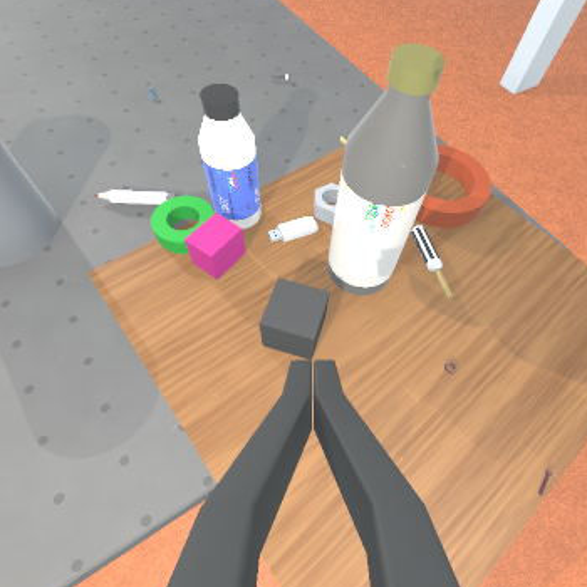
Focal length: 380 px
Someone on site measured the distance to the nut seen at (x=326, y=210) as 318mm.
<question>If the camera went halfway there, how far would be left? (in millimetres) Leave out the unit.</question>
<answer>159</answer>
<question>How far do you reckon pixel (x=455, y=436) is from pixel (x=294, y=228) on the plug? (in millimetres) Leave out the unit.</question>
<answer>197</answer>
